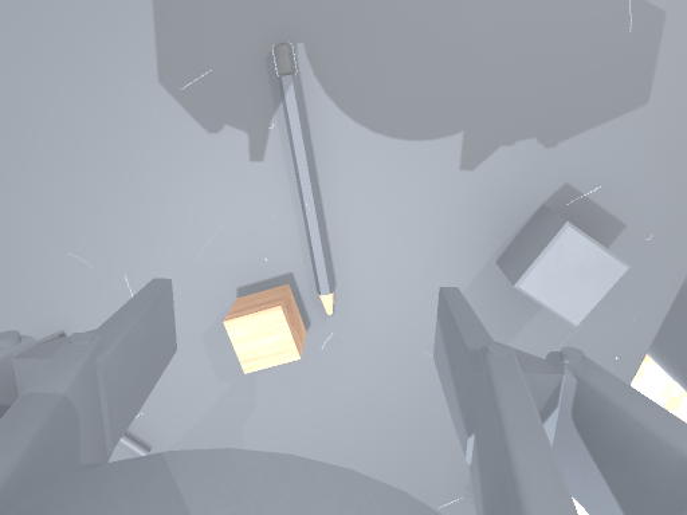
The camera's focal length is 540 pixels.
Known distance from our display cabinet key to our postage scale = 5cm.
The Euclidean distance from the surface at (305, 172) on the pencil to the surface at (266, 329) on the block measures 8cm.
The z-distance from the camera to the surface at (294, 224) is 27cm.
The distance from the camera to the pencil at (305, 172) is 25cm.
